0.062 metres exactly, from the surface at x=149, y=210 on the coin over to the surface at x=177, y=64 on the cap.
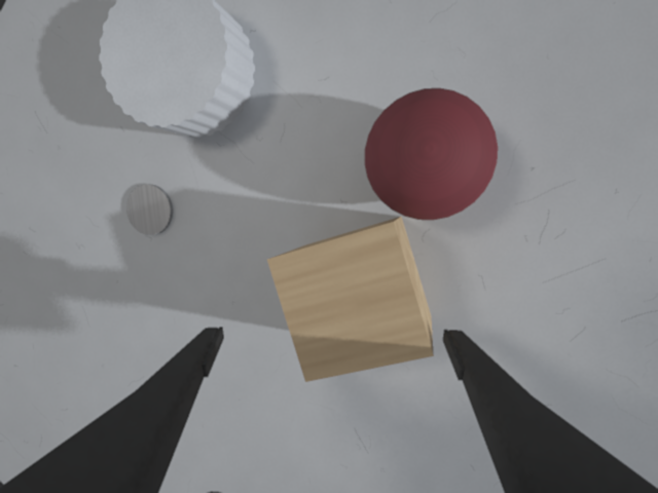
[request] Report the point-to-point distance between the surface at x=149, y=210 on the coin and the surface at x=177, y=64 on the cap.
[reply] 0.062 metres
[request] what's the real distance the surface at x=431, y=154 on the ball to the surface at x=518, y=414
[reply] roughly 0.065 metres
